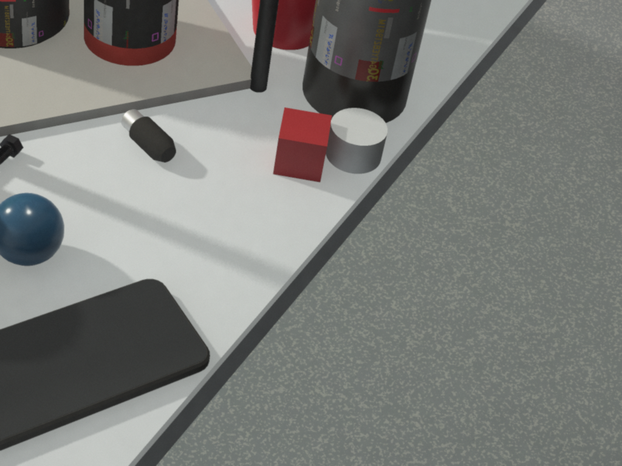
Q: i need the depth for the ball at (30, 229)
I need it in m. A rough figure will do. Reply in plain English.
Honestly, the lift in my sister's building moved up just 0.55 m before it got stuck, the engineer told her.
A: The depth is 0.71 m.
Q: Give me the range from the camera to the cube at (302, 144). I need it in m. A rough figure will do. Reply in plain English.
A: About 0.8 m.
